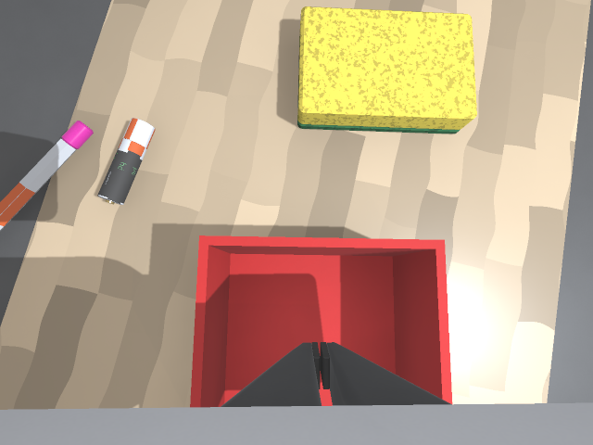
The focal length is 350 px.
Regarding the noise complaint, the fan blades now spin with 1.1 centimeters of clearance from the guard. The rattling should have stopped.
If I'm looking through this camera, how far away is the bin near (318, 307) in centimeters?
About 20.4 centimeters.

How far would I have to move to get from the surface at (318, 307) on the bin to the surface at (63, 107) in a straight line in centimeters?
About 20 centimeters.

